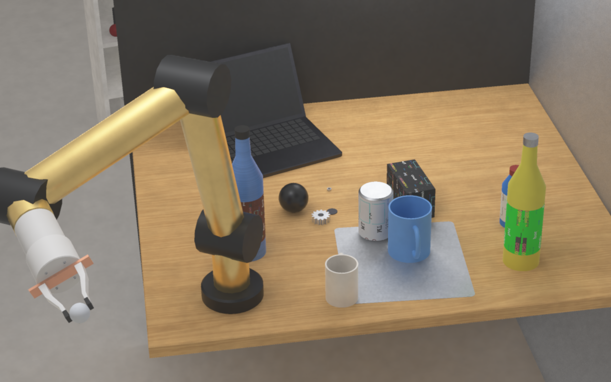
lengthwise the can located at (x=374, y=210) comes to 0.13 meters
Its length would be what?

0.13 meters

